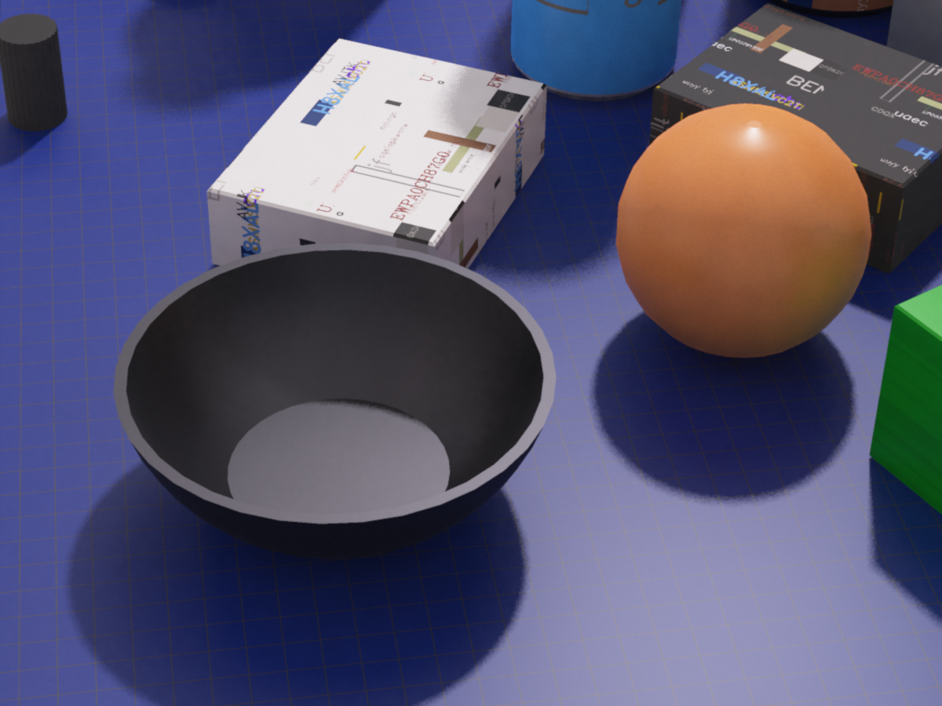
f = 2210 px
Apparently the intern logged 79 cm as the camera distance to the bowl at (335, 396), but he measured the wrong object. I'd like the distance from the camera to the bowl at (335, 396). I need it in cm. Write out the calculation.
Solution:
Actual size: about 10.3 cm
Opposite edges: (115, 401), (553, 401)
Size in the image = 553 - 115 = 438 px
Distance from the camera = focal length * actual size / size in the image = 2210 * 10.3 / 438 = 52.0 cm
